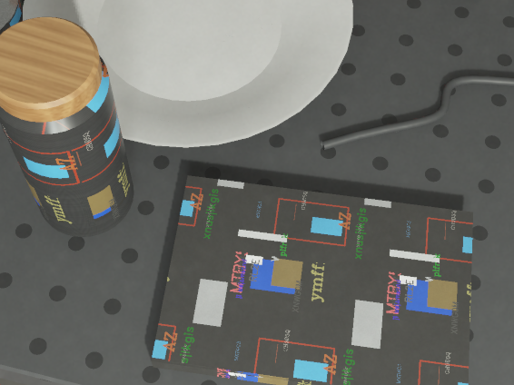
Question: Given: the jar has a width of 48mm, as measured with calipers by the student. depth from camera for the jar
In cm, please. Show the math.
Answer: True size = 4.8 cm, as given
Opposite edges: (12, 149), (114, 103)
Size in the image = sqrt((114 - 12)**2 + (149 - 103)**2) = 112 px
Focal length ~ 830 px
Depth = focal length * true size / size in the image = 830 * 4.8 / 112 = 35.6 cm
